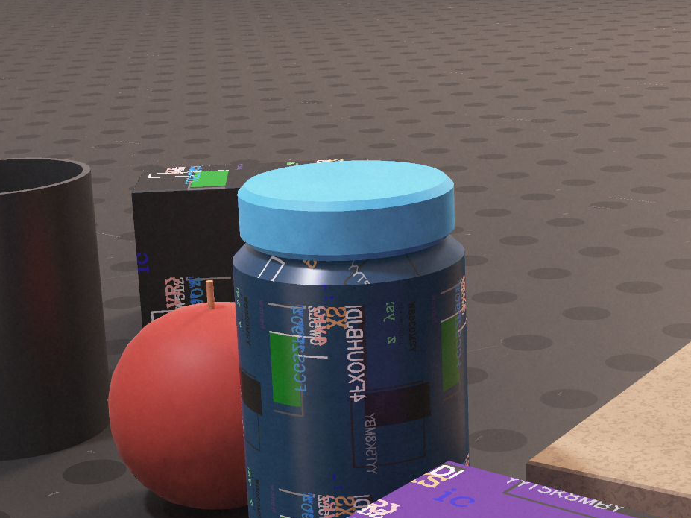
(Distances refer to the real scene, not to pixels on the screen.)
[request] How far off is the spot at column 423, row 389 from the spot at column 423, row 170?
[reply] 6 centimetres
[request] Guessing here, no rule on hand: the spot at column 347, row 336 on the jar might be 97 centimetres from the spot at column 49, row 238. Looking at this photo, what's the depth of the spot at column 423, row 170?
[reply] 38 centimetres
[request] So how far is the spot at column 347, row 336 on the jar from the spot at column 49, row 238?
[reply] 23.6 centimetres
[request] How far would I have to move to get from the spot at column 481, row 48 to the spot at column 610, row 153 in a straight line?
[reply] 77.1 centimetres
